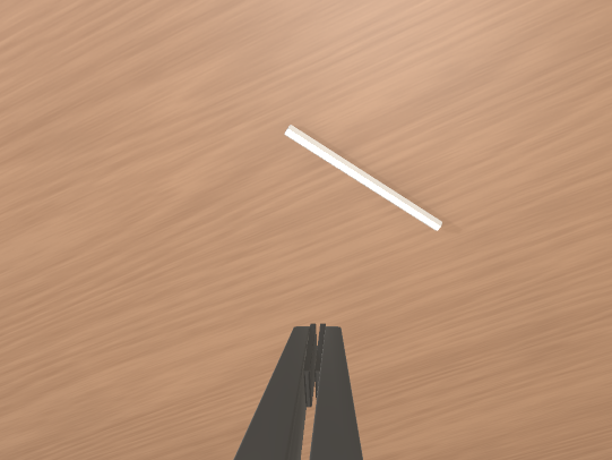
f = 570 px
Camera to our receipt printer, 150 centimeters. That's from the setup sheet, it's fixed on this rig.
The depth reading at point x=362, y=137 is 20.1 centimeters.
